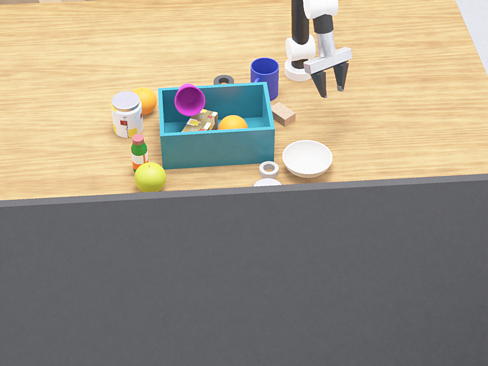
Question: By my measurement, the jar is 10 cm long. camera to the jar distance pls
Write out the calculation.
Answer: Real span: about 10.0 cm (your figure)
Opposite edges: (124, 91), (130, 137)
Span in the image = sqrt((130 - 124)^2 + (137 - 91)^2) = 46 px
Focal length: about 950 px
Distance = focal length * real span / span in the image = 950 * 10.0 / 46 = 206.5 cm
